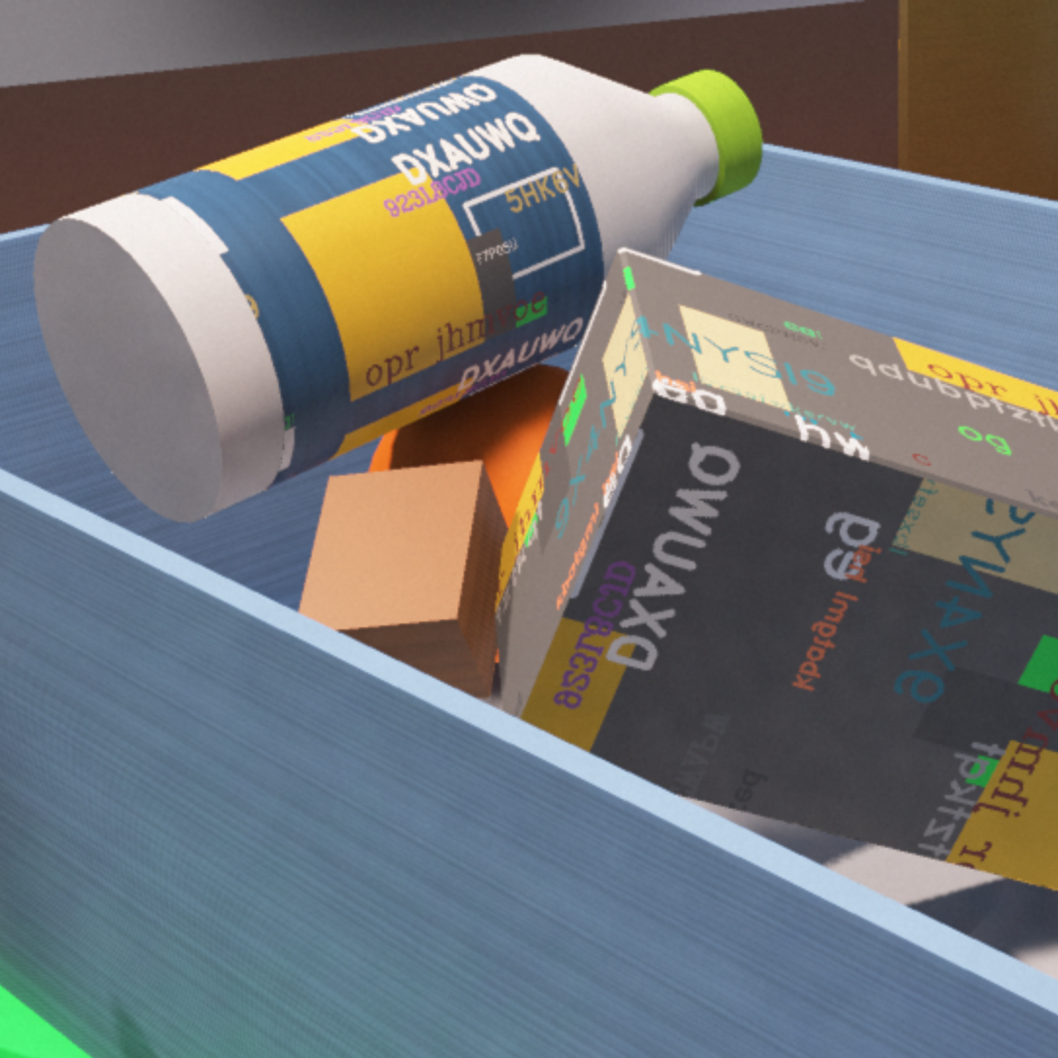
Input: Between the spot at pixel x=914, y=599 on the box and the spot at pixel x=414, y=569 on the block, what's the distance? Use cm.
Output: about 9.4 cm
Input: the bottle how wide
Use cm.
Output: about 6.3 cm
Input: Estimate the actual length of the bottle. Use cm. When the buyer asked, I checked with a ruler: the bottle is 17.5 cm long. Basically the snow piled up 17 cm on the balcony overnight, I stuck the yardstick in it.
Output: 17.5 cm
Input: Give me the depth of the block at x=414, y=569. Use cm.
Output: about 40.2 cm
